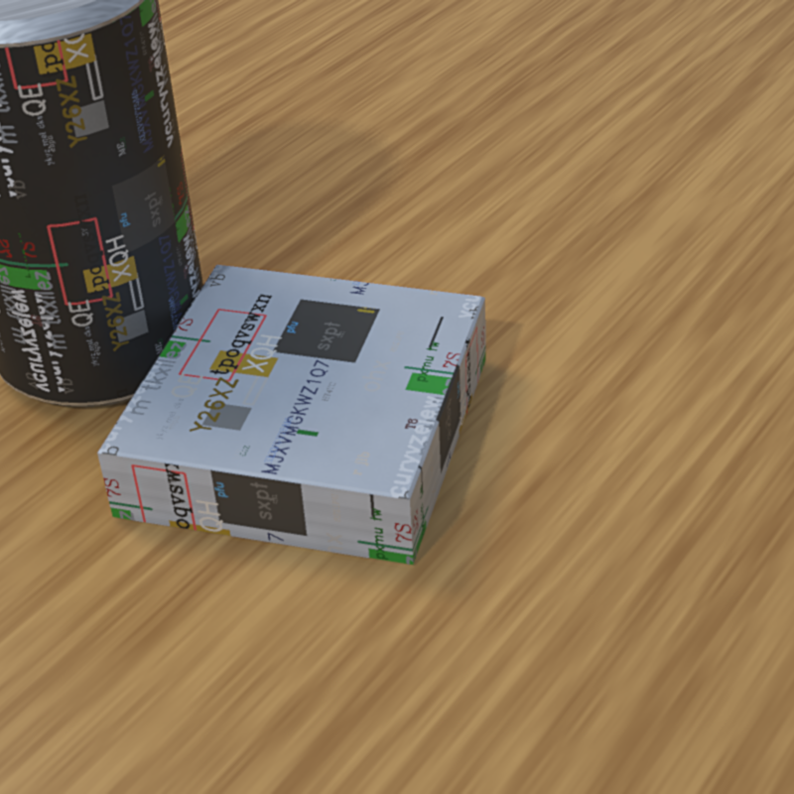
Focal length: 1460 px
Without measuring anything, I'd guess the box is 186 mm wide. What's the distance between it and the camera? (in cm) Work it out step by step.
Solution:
Physical size ~ 8.8 cm
Opposite edges: (142, 382), (458, 432)
Size in pixels = sqrt((458 - 142)**2 + (432 - 382)**2) = 320 px
Distance from the camera = focal length * physical size / size in pixels = 1460 * 8.8 / 320 = 40.2 cm
